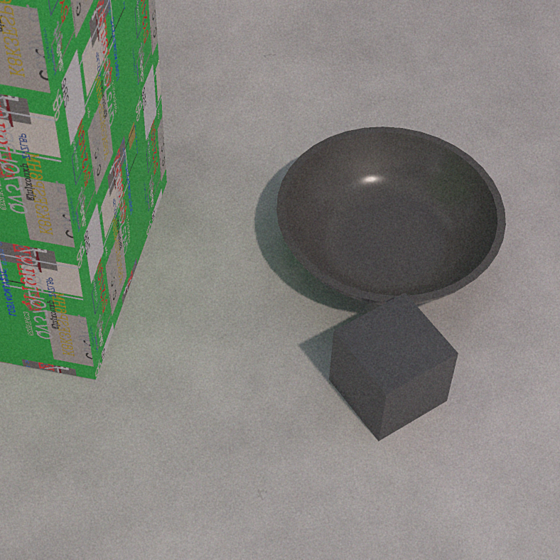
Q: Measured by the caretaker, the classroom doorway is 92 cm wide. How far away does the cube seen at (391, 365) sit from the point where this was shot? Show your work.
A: Actual span ≈ 4.1 cm
Edges: (341, 394), (442, 335)
Span in pixels = √((442 − 341)² + (394 − 335)²) = 117 px
Focal length ≈ 1310 px
Depth = focal length × actual span ÷ span in pixels = 1310 × 4.1 ÷ 117 = 45.9 cm
